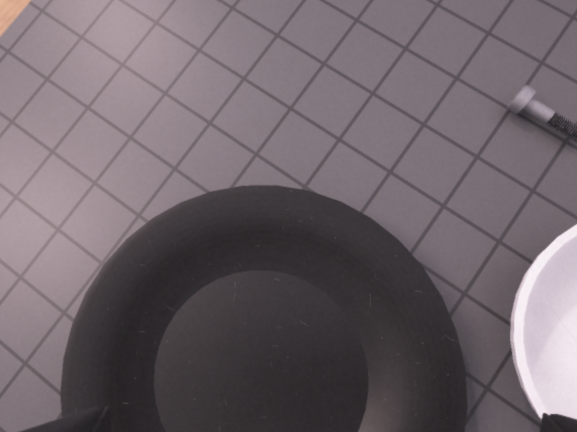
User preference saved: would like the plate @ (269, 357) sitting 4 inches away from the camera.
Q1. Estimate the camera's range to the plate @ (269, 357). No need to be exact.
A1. 7 inches

